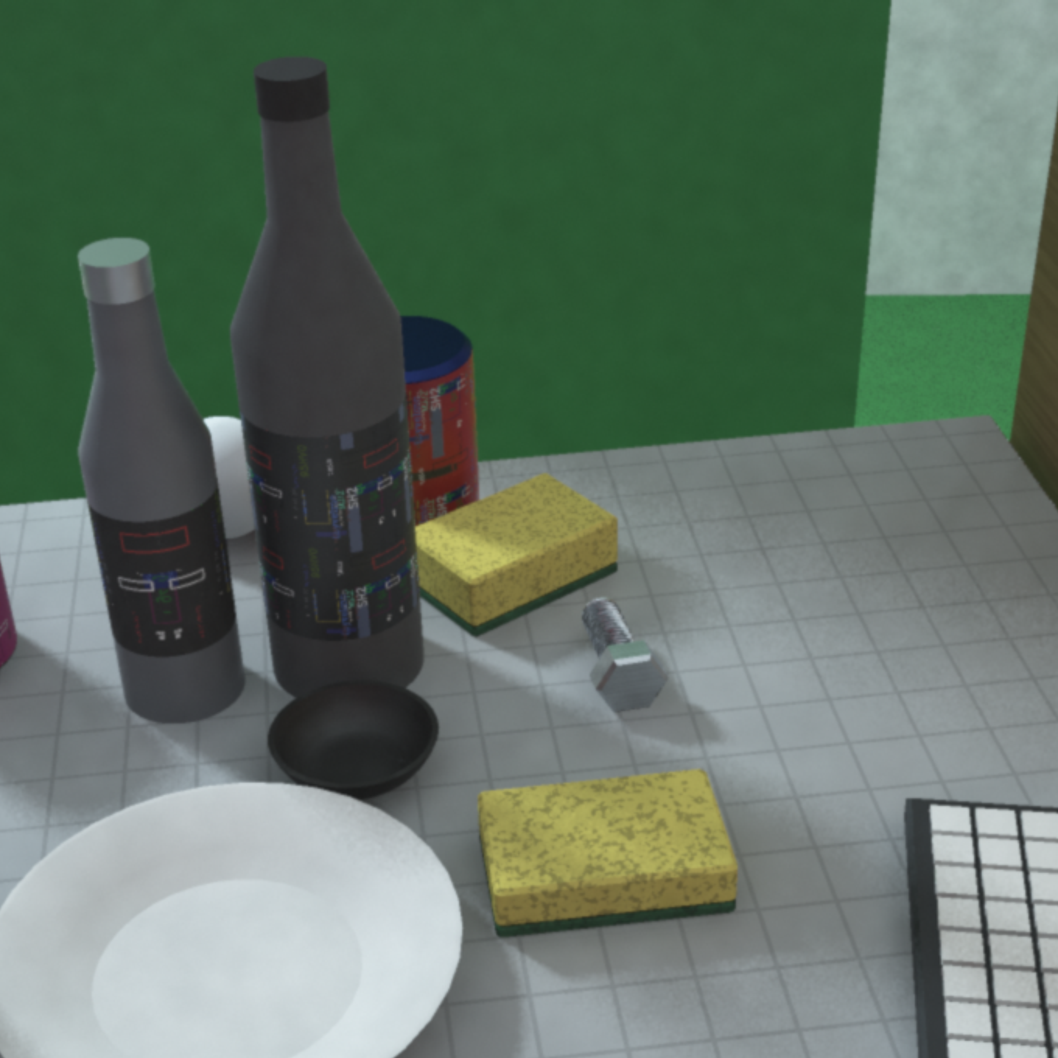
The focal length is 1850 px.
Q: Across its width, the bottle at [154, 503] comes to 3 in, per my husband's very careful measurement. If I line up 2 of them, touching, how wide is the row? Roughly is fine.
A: 6 in
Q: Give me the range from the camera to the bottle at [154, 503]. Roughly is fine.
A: 43 in
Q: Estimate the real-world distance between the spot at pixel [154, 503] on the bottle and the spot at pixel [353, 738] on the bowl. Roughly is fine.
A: 8 in
